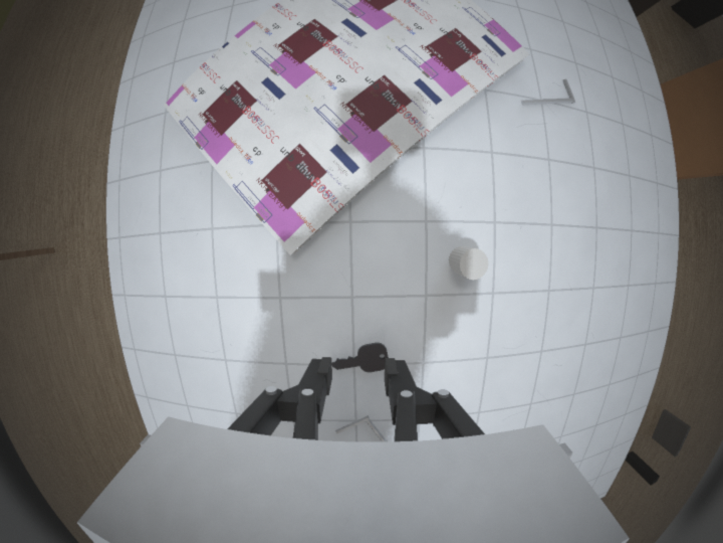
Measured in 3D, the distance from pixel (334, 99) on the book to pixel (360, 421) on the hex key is 239 mm.
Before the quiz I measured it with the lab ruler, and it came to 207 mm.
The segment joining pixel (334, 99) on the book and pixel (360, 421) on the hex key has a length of 207 mm.
